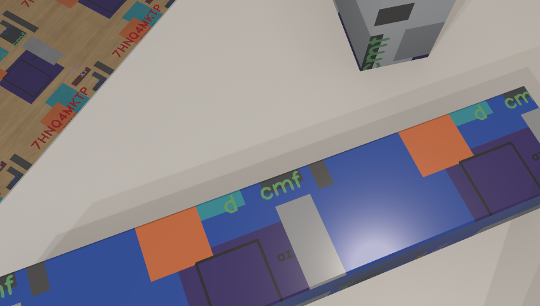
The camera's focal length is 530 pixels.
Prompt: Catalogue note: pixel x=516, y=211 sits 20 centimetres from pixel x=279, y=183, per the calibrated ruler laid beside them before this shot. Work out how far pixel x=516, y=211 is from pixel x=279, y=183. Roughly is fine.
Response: 20 centimetres.

